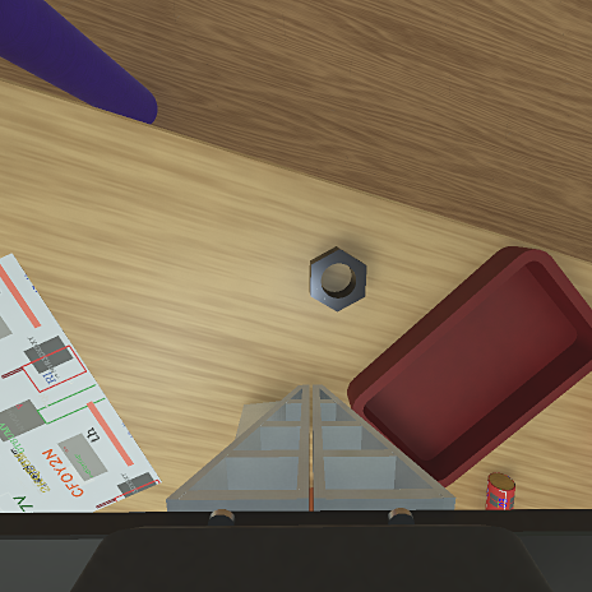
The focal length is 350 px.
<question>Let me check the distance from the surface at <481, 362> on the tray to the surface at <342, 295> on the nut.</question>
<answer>13.1 centimetres</answer>
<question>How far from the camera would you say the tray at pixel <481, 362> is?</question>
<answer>27.3 centimetres</answer>
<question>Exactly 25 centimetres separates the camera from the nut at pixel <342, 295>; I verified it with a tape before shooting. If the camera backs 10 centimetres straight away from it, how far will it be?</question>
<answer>35 centimetres</answer>
